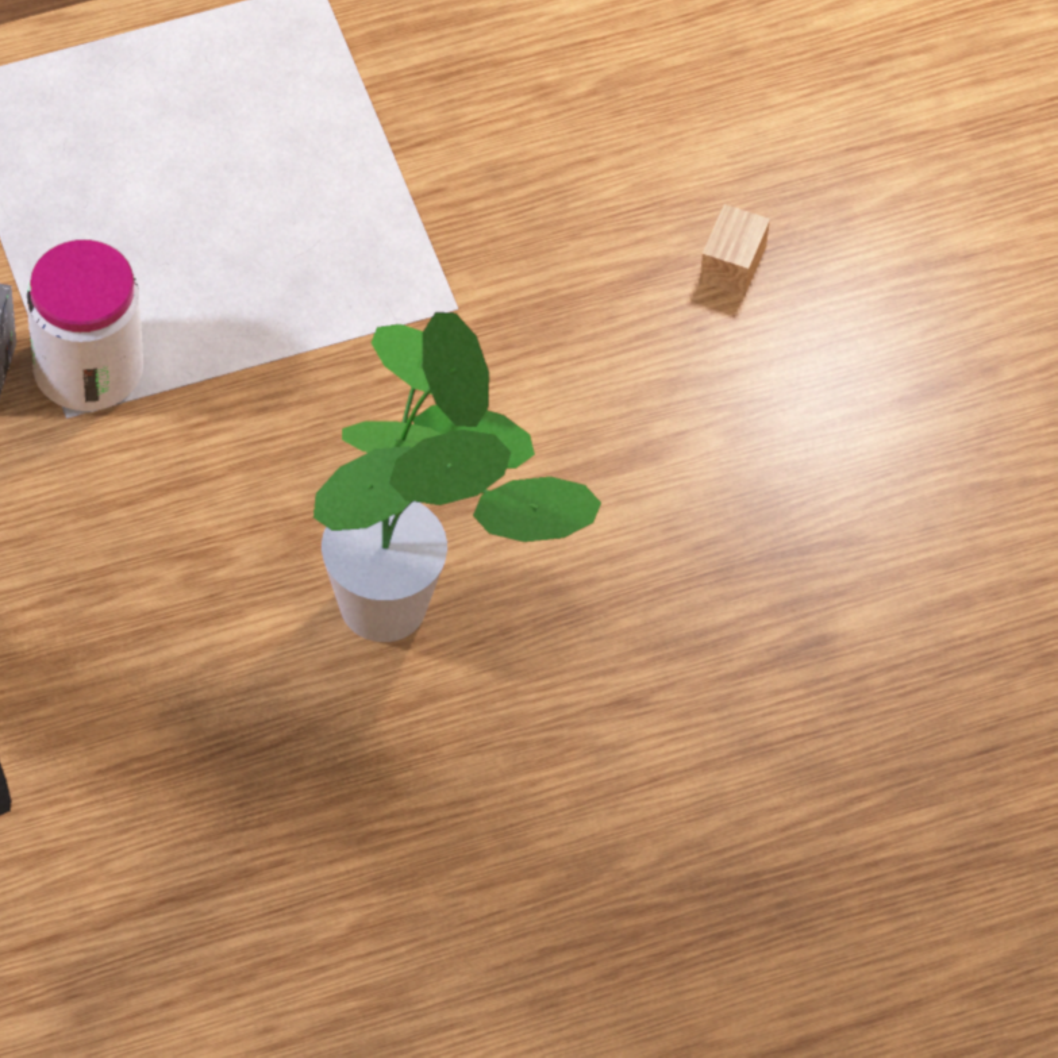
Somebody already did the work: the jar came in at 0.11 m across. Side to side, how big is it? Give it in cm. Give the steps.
Physical size ≈ 11.0 cm (as stated)
No estimate is needed, so the answer is 11.0 cm.
